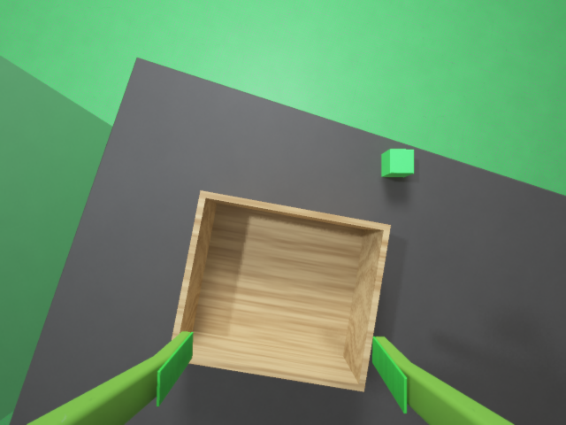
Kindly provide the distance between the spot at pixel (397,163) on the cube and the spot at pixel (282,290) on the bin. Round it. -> The spot at pixel (397,163) on the cube and the spot at pixel (282,290) on the bin are 6 inches apart.
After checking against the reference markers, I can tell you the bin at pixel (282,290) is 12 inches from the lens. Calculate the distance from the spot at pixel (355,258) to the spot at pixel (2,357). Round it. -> From the spot at pixel (355,258) to the spot at pixel (2,357) it is 34 inches.
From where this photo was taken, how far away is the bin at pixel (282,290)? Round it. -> The scene depth at the bin at pixel (282,290) is 12 inches.
